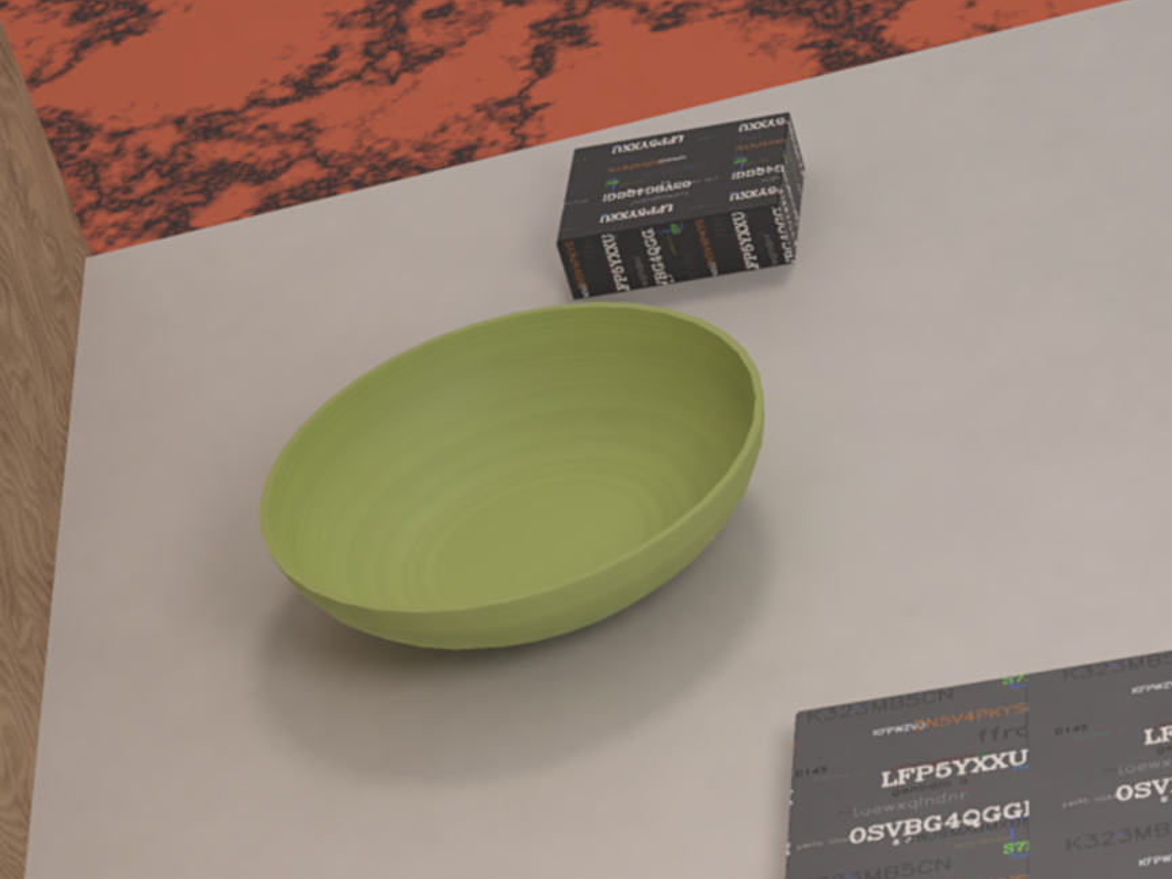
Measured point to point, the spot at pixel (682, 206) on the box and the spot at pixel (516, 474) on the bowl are 0.15 m apart.
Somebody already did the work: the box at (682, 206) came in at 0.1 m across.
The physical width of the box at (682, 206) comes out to 0.1 m.
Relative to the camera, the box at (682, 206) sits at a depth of 1.74 m.
